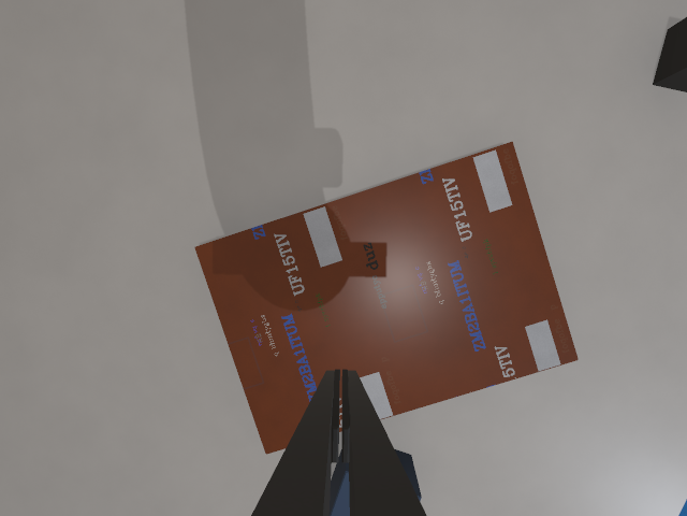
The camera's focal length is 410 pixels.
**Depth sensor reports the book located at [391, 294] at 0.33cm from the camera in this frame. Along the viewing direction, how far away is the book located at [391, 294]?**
Roughly 28cm. The 0.33cm figure must have the wrong number or unit.

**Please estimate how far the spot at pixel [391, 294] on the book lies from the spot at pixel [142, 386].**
20cm

